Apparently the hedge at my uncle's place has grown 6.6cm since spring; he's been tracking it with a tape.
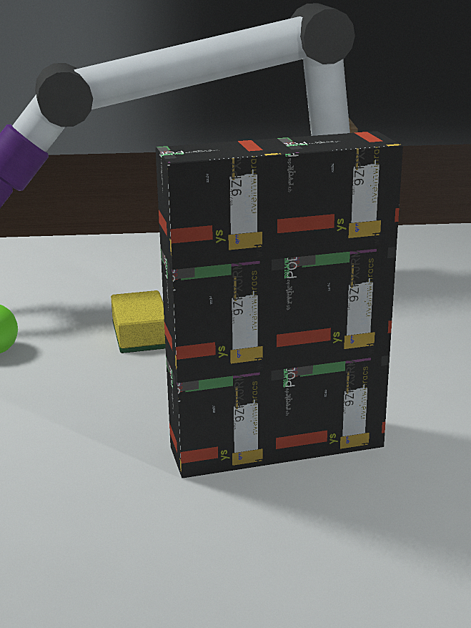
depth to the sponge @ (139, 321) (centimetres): 111.6
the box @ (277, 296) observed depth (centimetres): 82.8
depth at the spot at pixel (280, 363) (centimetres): 85.6
